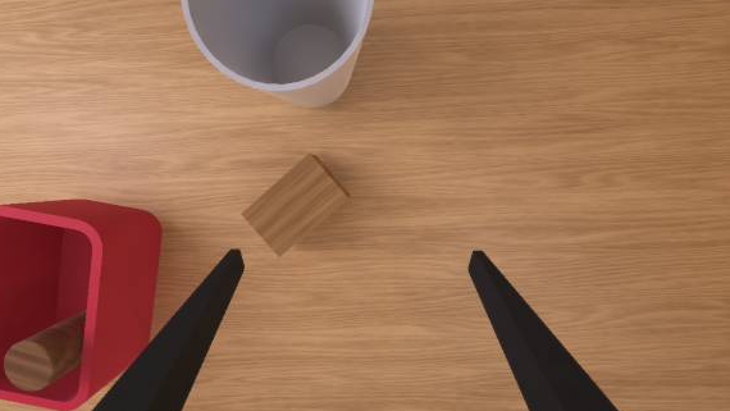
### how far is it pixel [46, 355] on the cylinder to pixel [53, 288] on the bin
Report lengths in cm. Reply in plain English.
That's roughly 9 cm.

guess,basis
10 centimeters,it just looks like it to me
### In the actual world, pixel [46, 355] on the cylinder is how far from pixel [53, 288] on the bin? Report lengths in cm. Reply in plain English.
I get 9 cm.

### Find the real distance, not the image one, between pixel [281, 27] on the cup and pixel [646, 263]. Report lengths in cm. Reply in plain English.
That's roughly 32.3 cm.

